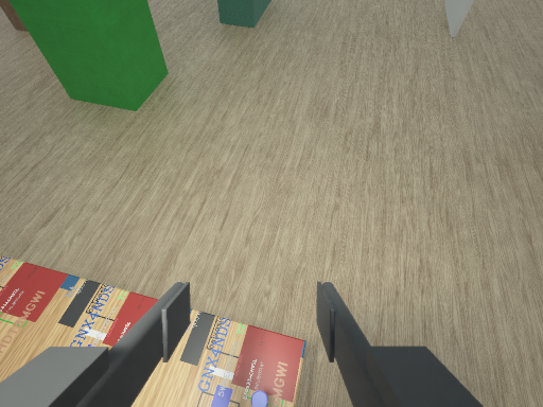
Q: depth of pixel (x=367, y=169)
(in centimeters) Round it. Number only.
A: 148
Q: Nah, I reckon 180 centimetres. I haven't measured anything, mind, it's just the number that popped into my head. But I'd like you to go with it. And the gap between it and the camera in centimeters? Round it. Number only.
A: 148
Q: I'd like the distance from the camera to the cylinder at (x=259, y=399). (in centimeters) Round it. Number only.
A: 34
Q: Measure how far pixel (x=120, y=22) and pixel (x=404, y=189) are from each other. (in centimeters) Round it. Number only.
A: 162
